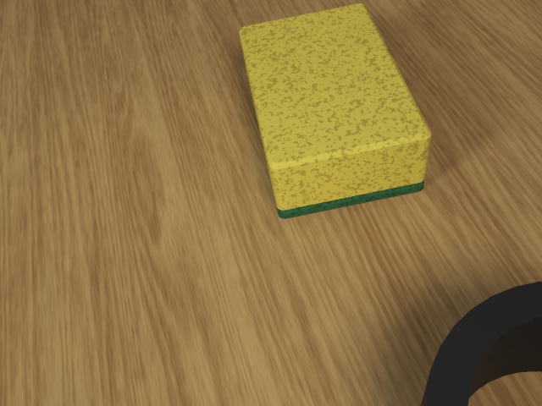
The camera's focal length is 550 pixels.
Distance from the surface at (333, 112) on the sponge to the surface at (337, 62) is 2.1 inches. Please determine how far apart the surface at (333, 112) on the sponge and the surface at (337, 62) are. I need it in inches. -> 2.1
